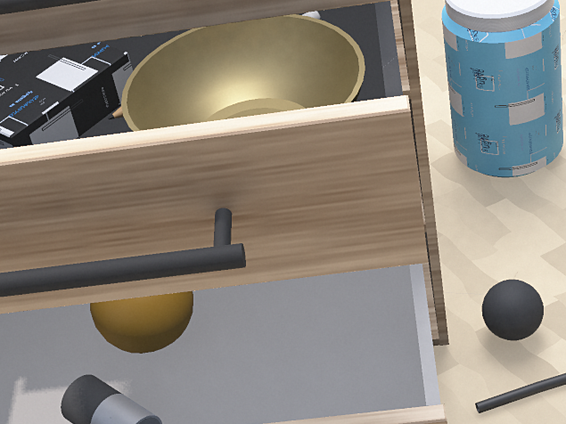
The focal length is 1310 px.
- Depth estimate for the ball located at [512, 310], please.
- 83.9 centimetres
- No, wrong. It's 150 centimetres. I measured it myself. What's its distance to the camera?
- 150 centimetres
